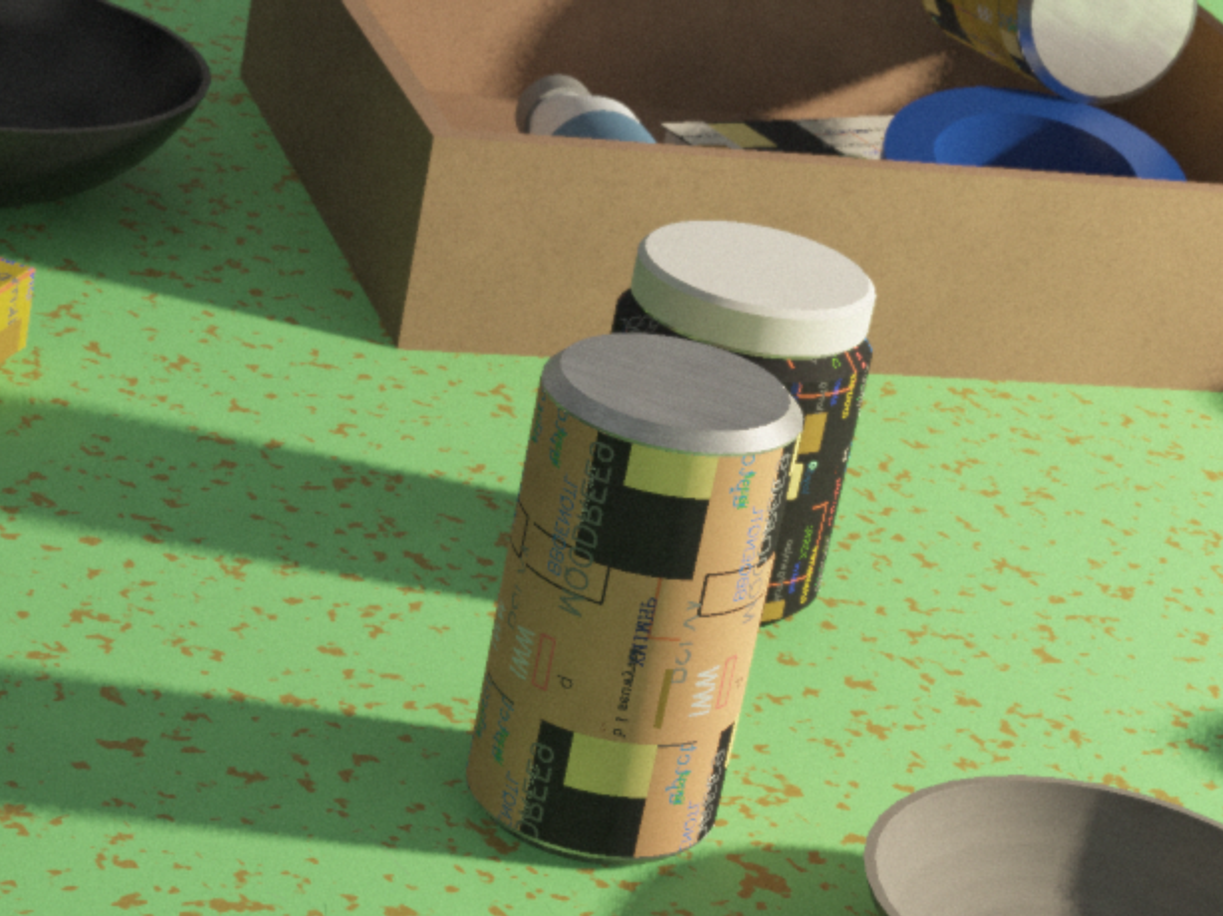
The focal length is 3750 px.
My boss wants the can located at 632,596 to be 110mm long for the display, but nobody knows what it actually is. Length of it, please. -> Around 134mm
